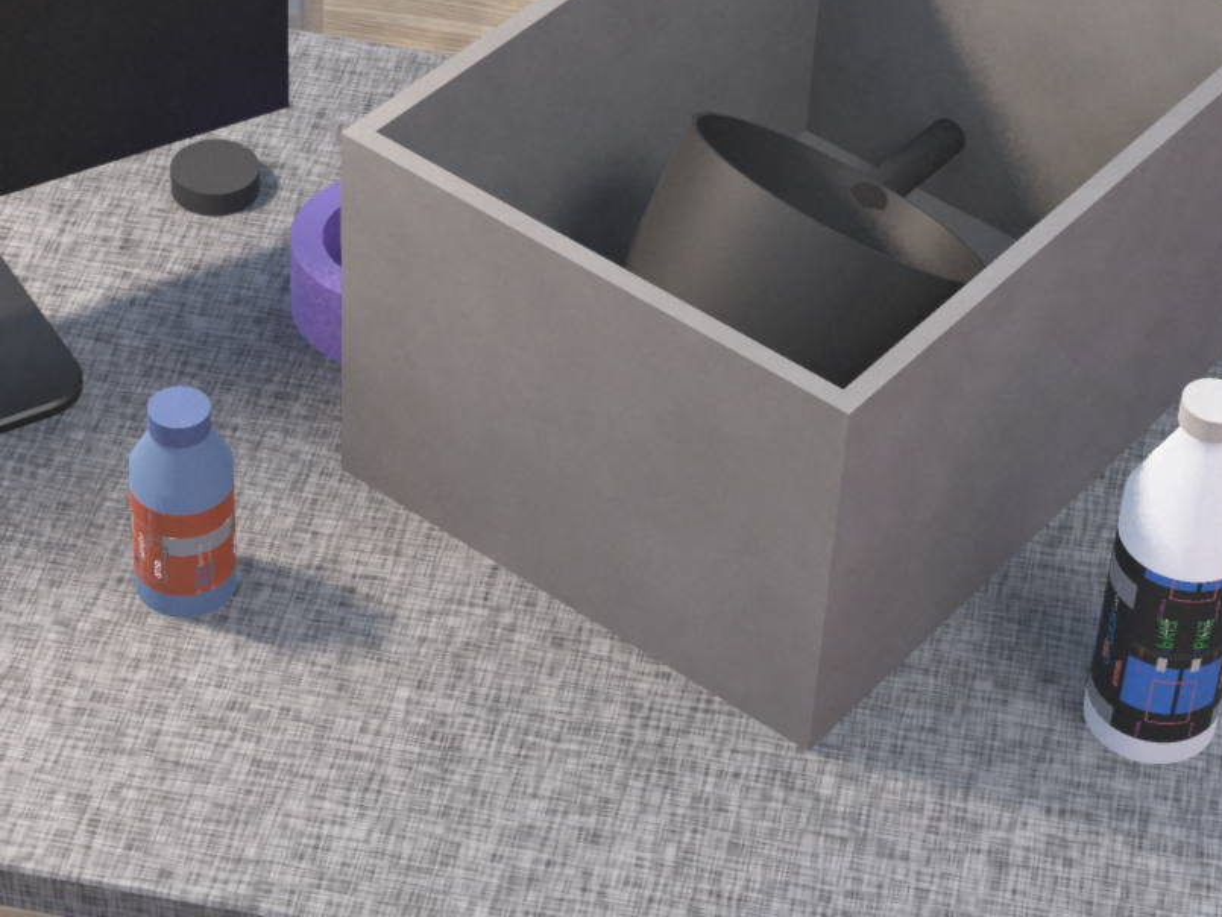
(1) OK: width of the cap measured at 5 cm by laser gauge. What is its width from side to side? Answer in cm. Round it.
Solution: 5 cm
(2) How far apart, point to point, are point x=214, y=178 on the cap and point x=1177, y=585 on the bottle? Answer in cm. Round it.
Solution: Approximately 66 cm
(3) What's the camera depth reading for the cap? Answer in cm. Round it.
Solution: Approximately 211 cm
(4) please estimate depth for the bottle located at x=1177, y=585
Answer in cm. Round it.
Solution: Approximately 177 cm
